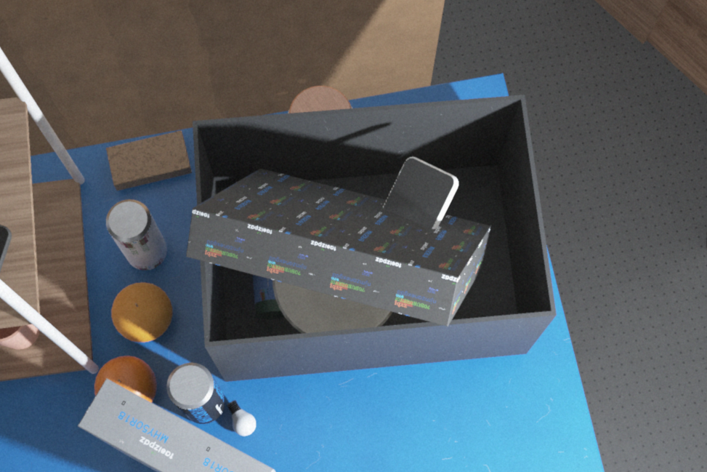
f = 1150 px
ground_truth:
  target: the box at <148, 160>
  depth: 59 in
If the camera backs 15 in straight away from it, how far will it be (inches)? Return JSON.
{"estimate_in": 74}
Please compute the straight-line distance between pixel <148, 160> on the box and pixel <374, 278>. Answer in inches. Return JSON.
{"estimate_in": 18.4}
